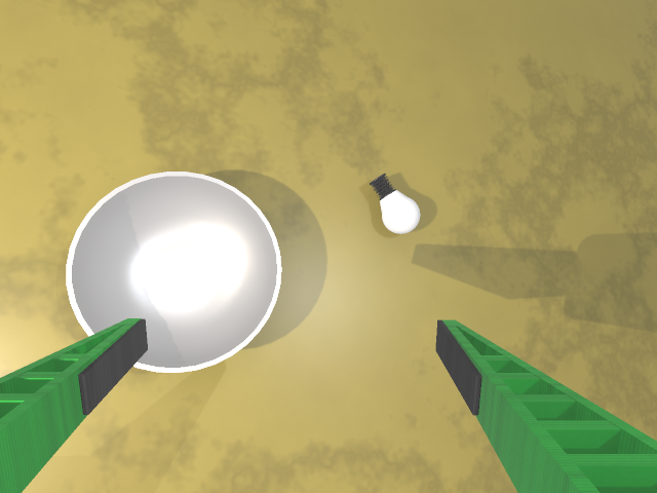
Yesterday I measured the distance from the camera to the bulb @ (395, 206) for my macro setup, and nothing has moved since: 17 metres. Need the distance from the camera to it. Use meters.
It looks closer to 0.336 metres, so I'd double-check that 17 metres.

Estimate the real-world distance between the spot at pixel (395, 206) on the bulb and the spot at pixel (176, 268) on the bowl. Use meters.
0.175 metres

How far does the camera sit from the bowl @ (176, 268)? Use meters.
0.299 metres

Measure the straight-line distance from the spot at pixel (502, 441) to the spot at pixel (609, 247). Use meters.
0.43 metres

